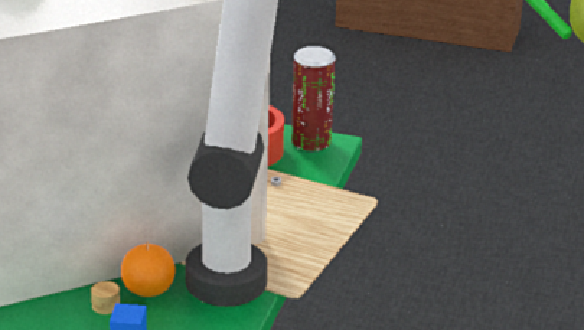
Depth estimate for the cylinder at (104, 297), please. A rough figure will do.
160 centimetres
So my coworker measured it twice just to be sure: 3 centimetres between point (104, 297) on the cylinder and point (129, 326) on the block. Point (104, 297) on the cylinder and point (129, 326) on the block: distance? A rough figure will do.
3 centimetres
